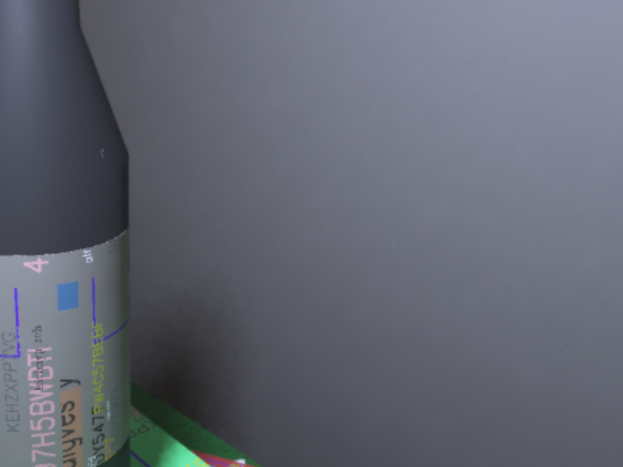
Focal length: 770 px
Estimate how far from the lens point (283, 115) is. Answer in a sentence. I'd say 0.493 m.
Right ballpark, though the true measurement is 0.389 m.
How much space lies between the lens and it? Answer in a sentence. The depth is 0.389 m.
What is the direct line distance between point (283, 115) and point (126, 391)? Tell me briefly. 0.214 m
